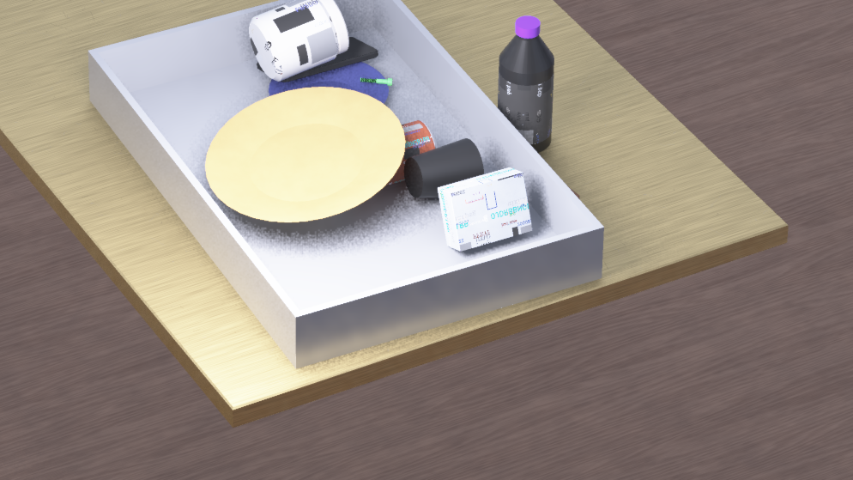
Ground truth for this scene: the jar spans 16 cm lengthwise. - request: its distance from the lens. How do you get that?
Actual size ≈ 16.0 cm, as given
Edge pixels: (255, 53), (343, 18)
Size in pixels = √((343 - 255)² + (53 - 18)²) = 95 px
Focal length ≈ 4430 px
Depth = focal length × actual size / size in pixels = 4430 × 16.0 / 95 = 746.1 cm
